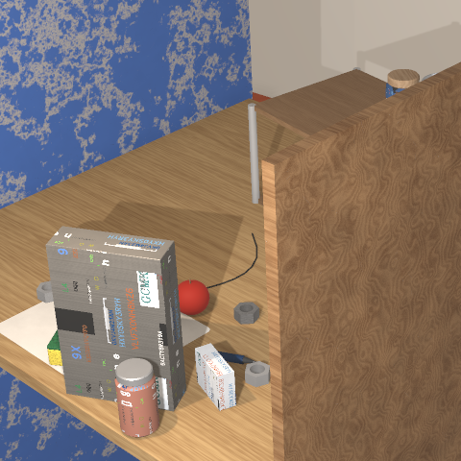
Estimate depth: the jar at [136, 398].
approximately 1.92 m

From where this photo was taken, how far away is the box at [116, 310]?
approximately 1.95 m

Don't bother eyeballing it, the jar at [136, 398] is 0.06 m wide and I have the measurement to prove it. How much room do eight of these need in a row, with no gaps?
0.48 m

